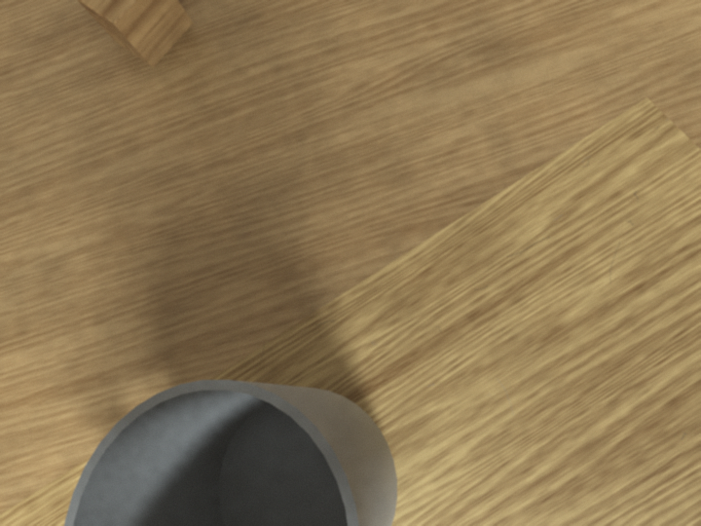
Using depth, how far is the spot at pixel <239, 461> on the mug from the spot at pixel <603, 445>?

16.7 centimetres

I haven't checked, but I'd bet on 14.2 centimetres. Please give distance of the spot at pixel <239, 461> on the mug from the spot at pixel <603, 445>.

16.7 centimetres

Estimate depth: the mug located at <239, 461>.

23.6 centimetres

